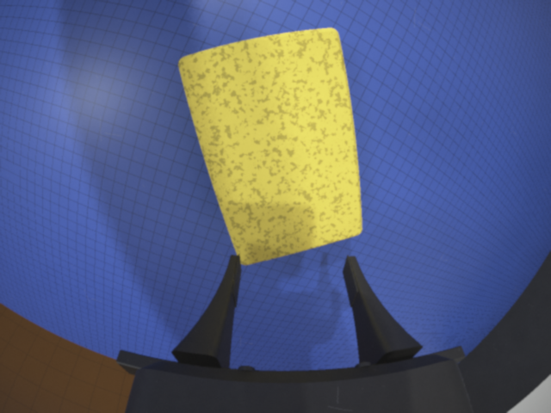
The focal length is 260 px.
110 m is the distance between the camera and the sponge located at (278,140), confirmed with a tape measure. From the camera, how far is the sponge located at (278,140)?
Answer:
That 110 m doesn't fit this picture. I'd estimate 113 millimetres.
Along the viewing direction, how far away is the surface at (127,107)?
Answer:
123 millimetres
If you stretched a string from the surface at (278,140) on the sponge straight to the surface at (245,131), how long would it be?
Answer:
15 millimetres
